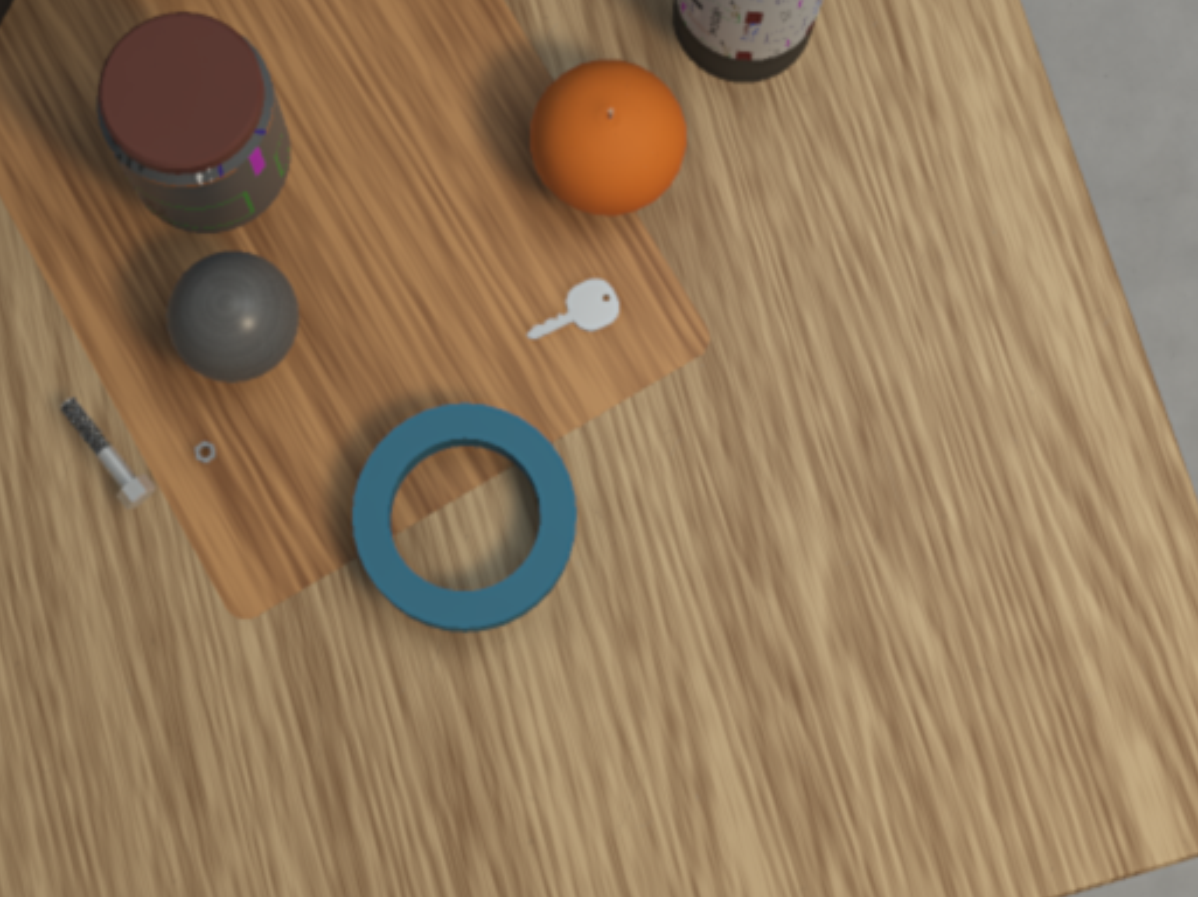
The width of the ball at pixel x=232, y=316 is 0.2 feet.
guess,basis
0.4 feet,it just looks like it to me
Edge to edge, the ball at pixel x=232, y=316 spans 0.2 feet.
